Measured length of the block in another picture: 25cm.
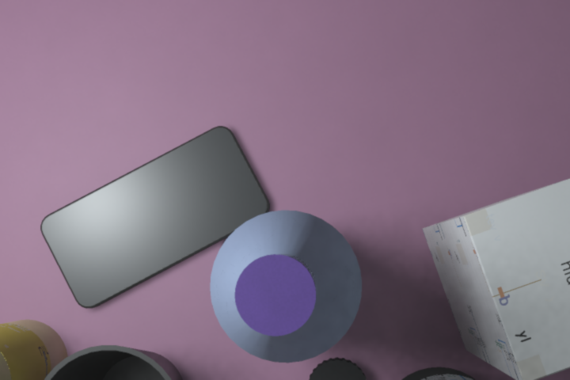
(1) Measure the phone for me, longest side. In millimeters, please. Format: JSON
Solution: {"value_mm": 151}
